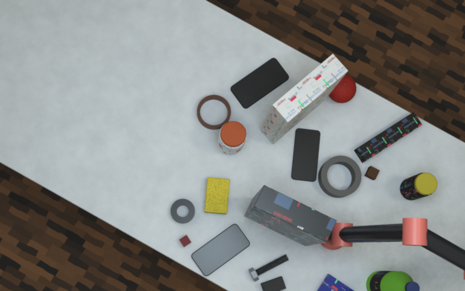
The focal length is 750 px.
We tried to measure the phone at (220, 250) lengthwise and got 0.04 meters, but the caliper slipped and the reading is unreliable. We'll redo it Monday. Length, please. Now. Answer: around 0.15 meters
